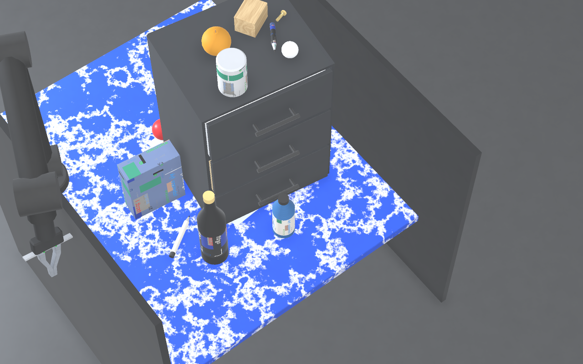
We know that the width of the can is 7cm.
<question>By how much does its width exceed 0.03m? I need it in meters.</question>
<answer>0.04m.</answer>
